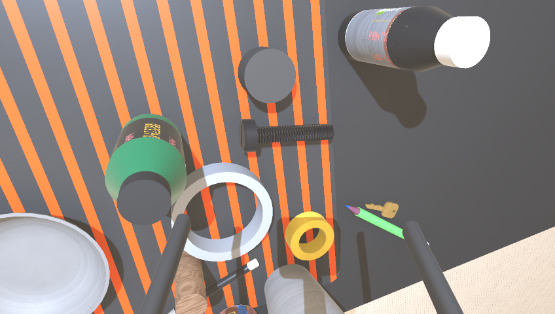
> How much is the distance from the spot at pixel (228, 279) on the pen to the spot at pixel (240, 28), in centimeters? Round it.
25cm
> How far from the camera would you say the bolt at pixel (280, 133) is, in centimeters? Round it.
32cm
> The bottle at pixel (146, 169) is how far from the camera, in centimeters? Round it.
21cm
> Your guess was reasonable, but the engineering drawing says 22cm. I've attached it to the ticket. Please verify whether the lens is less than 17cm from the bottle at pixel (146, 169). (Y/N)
N
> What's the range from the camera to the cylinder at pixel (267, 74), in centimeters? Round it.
30cm
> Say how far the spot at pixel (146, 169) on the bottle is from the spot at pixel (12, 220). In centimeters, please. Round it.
17cm
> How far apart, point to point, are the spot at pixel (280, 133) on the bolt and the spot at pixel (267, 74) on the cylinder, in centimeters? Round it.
6cm
